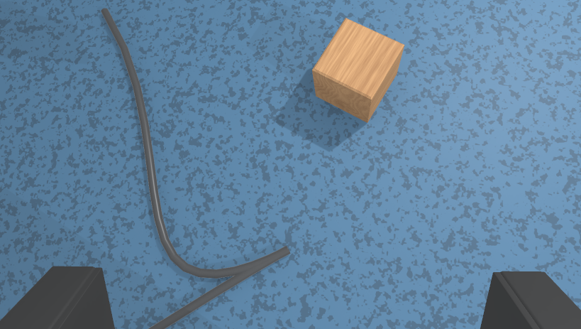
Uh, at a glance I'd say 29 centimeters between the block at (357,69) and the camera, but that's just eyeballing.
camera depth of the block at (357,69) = 25 centimeters
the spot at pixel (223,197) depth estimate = 28 centimeters
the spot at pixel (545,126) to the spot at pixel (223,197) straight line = 21 centimeters
